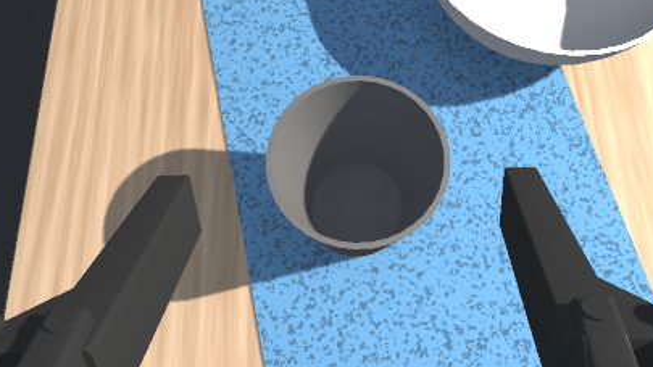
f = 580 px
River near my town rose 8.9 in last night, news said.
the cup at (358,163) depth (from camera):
14.7 in
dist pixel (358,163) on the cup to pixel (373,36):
3.9 in
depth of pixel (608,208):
14.2 in
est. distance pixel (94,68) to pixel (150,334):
13.3 in
